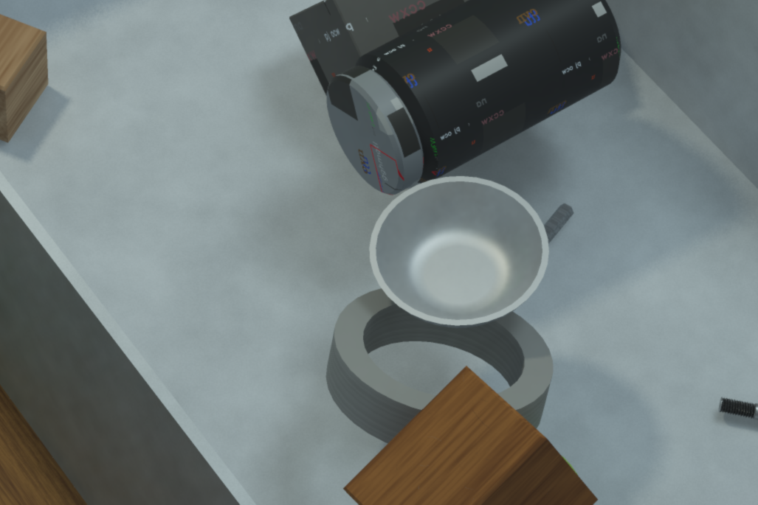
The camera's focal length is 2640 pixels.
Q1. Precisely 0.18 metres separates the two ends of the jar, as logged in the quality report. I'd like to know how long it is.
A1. 0.18 metres

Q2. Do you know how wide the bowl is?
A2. about 0.1 metres

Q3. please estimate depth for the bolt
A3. about 1.56 metres

